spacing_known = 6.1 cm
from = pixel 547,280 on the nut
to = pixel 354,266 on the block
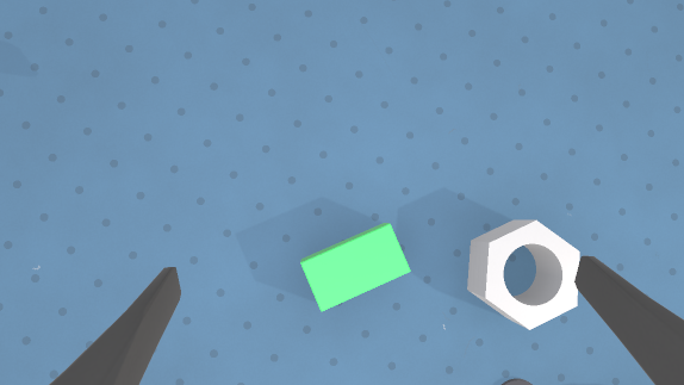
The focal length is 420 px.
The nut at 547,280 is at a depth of 13 cm.
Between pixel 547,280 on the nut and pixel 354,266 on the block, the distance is 6.1 cm.
